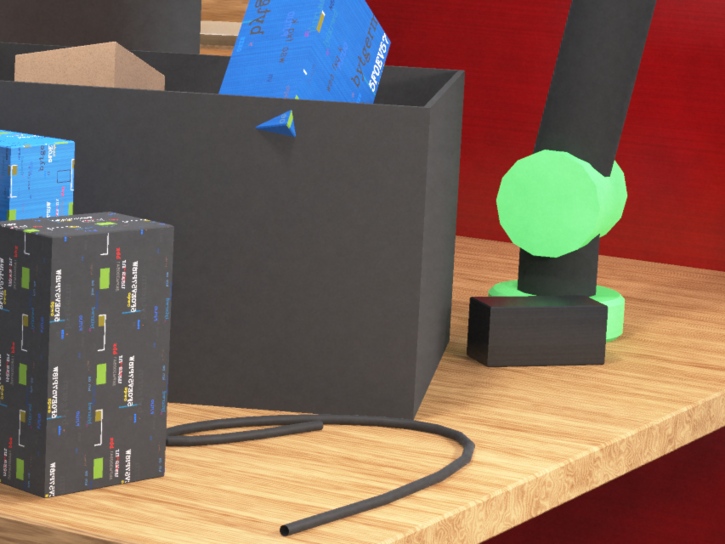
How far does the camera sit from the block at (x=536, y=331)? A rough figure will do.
about 2 metres
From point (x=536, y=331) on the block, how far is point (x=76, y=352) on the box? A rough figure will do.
about 0.5 metres
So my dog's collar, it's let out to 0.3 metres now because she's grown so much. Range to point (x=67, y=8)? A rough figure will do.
about 2.6 metres
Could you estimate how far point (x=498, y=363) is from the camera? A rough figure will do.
about 2 metres
